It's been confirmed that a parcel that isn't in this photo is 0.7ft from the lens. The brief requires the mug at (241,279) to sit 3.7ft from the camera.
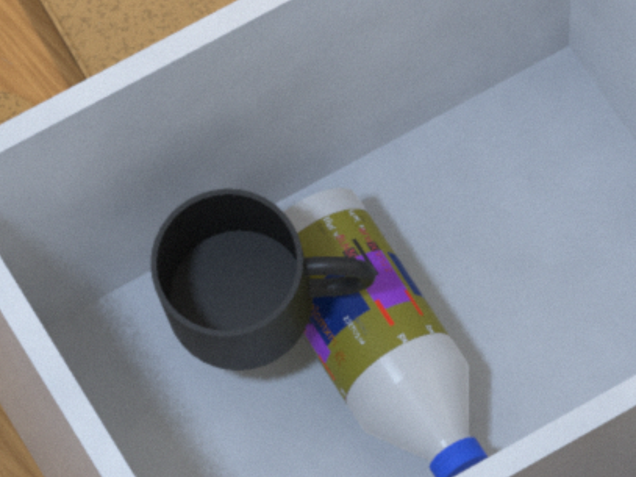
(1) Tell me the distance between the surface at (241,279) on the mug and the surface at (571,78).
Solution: Close to 0.8ft.
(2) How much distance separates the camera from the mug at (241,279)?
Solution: Somewhere near 7.2ft.
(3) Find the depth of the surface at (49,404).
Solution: It's roughly 6.6ft from the lens.
